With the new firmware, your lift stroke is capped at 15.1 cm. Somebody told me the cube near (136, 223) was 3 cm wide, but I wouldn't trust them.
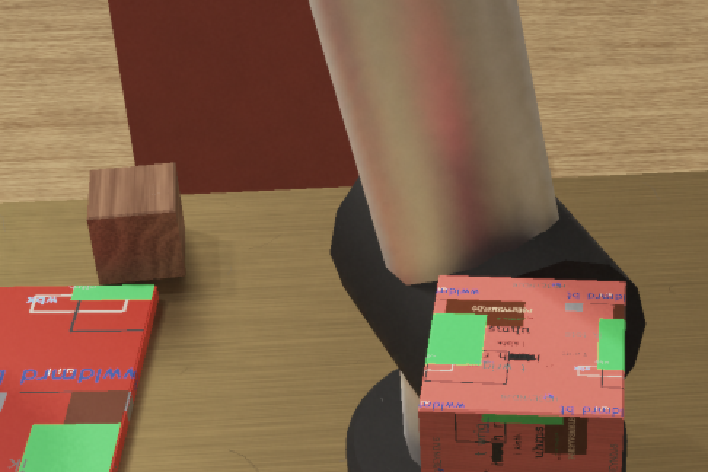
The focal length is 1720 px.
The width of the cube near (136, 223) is 4.9 cm.
